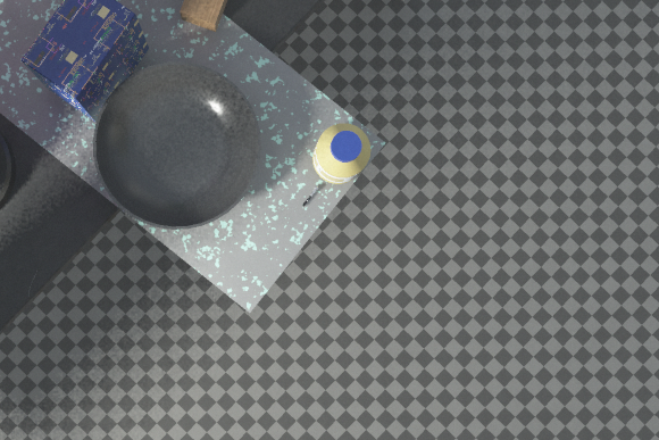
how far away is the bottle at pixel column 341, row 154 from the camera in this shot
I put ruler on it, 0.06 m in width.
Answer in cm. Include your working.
Actual size ≈ 6.0 cm (your figure)
Endpoints: (318, 142), (365, 165)
Size in pixels = √((365 - 318)² + (165 - 142)²) = 52 px
Focal length ≈ 1270 px
Distance = focal length · actual size / size in pixels = 1270 · 6.0 / 52 = 146.5 cm
